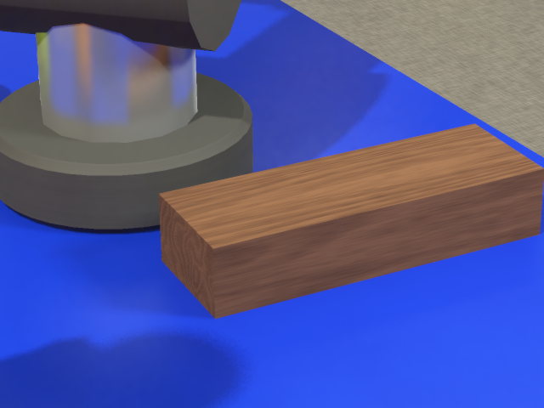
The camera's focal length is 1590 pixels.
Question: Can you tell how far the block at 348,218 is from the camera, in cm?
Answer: Roughly 66.9 cm.

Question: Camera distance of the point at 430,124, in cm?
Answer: Close to 83.6 cm.

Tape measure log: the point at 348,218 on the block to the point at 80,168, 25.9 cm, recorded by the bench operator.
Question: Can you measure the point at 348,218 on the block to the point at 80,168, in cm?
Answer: 25.9 cm

